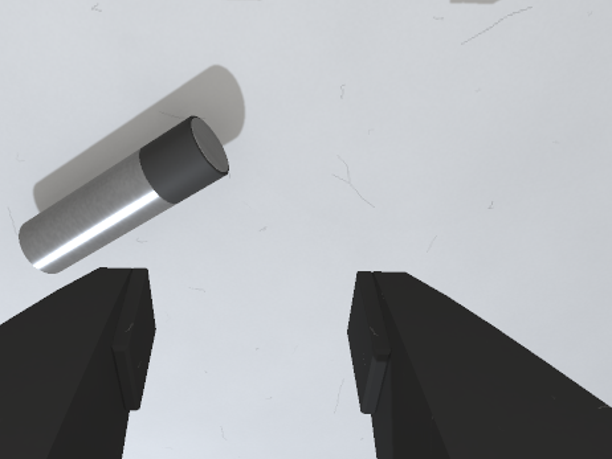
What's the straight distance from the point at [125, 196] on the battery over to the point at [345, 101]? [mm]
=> roughly 51 millimeters
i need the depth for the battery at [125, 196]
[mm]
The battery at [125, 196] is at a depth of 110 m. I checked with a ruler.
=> It looks closer to 112 millimeters, so I'd double-check that 110 m.
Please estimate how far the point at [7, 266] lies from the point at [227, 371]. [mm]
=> roughly 70 millimeters
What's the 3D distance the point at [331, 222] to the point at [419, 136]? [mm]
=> roughly 29 millimeters
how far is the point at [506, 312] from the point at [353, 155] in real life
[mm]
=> roughly 69 millimeters
